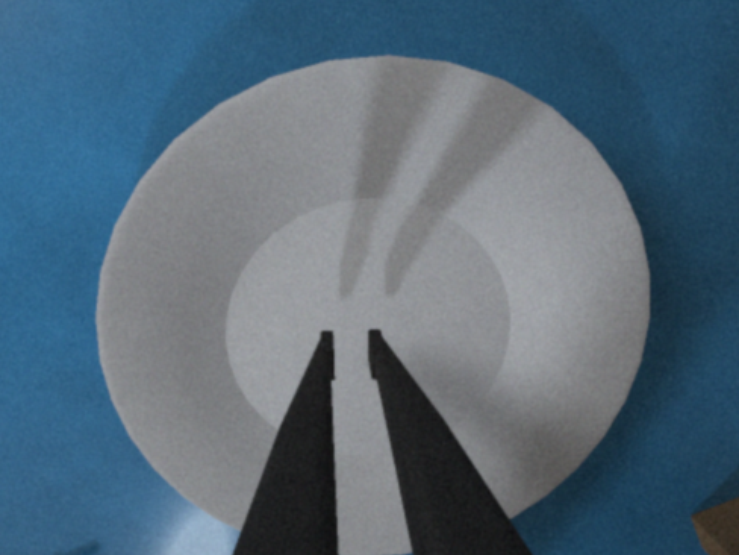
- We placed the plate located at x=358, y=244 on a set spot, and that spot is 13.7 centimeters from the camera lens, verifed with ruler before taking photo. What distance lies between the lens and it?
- That's 13.7 centimeters.
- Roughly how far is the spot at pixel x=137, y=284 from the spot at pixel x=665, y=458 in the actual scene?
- 22.6 centimeters
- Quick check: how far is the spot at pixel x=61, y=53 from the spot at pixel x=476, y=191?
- Straight line: 13.5 centimeters.
